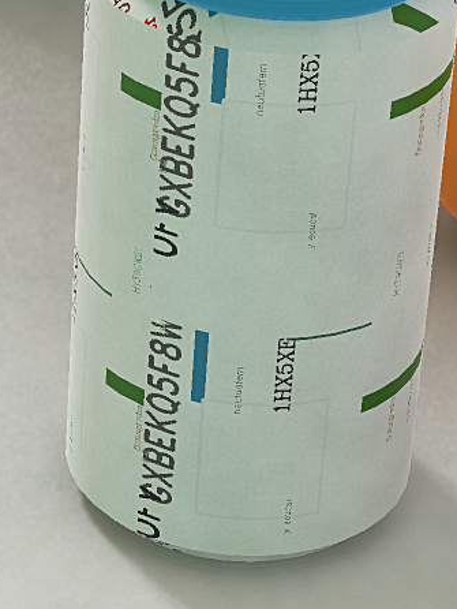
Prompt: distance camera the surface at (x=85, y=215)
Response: 688 millimeters from the camera.

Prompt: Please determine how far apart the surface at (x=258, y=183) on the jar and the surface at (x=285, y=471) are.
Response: About 73 millimeters apart.

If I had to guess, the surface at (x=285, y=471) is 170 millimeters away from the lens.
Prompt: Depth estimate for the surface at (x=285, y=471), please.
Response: It's 691 millimeters away.

